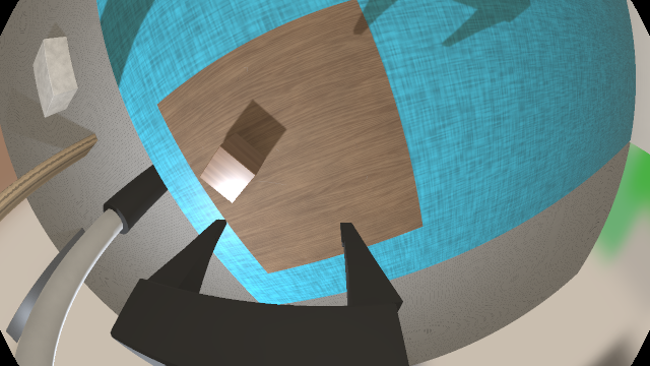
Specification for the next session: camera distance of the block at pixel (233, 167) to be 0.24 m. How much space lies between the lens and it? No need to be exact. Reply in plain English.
The z-distance from the camera to the block at pixel (233, 167) is 0.25 m.

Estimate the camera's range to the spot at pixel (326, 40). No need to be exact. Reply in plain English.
The spot at pixel (326, 40) is at a depth of 0.24 m.

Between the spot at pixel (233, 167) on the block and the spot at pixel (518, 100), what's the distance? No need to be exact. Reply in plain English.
The Euclidean distance from the spot at pixel (233, 167) on the block to the spot at pixel (518, 100) measures 0.47 m.

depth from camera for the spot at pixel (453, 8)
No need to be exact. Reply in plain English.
Relative to the camera, the spot at pixel (453, 8) sits at a depth of 0.21 m.

